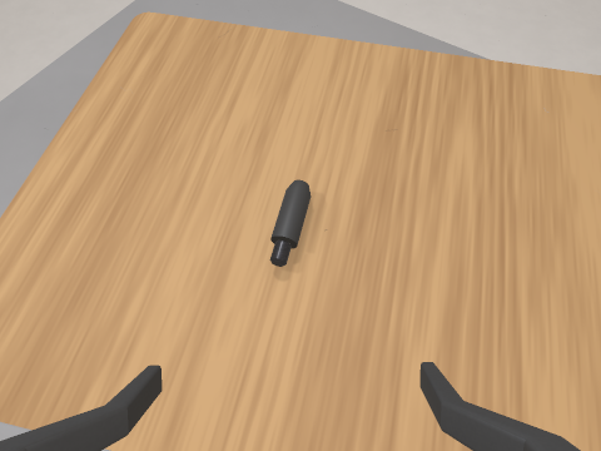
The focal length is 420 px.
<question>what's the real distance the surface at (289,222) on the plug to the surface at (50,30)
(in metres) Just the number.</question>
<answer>1.585</answer>
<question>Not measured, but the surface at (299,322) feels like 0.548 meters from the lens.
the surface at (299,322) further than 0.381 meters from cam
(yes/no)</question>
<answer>no</answer>
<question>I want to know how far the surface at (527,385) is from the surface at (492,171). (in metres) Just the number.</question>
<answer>0.134</answer>
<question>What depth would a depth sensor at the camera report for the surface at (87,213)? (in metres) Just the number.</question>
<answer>0.275</answer>
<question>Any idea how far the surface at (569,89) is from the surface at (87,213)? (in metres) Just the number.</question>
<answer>0.349</answer>
